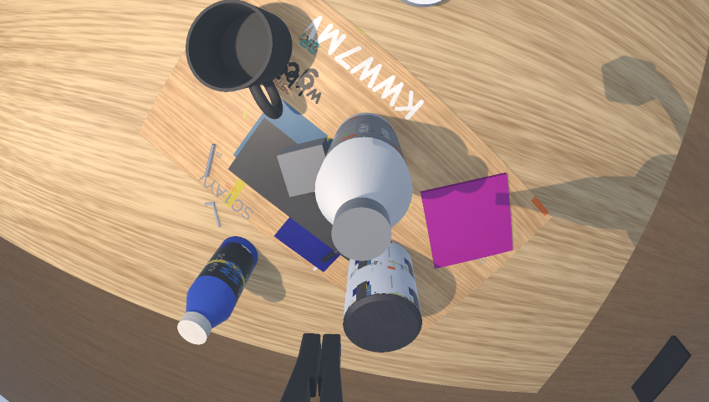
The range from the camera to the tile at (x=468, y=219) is 38.6 cm.
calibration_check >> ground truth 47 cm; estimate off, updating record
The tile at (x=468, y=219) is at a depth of 47 cm.
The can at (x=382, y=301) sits 37.1 cm from the camera.
